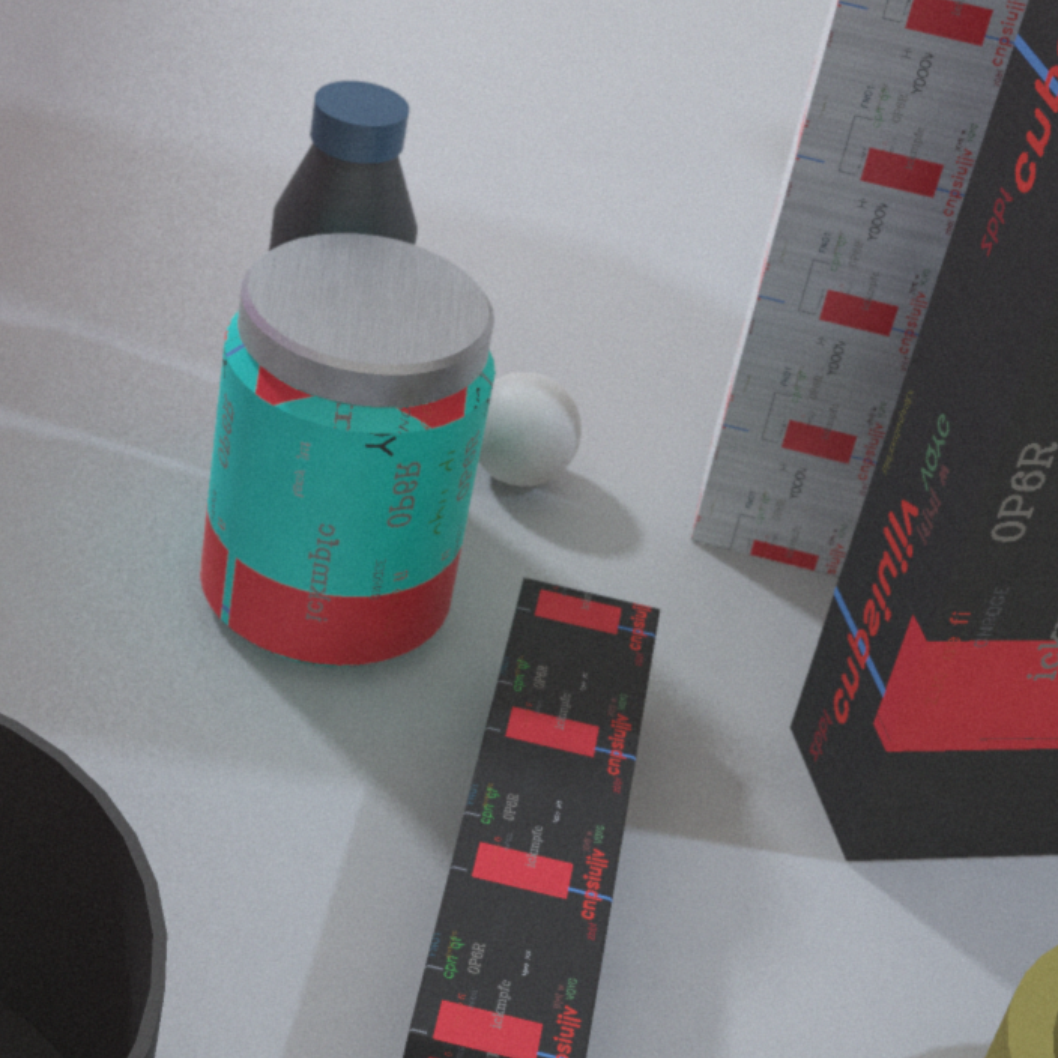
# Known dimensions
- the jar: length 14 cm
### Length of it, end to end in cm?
14

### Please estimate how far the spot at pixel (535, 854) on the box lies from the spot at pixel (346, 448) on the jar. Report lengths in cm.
13.7

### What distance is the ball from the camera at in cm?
79.7

